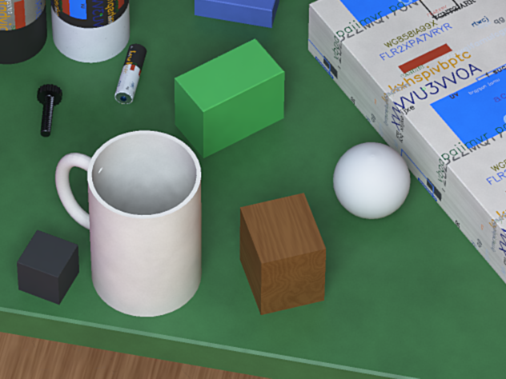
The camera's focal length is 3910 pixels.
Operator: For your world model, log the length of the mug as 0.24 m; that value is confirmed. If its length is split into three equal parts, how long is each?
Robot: 0.08 m
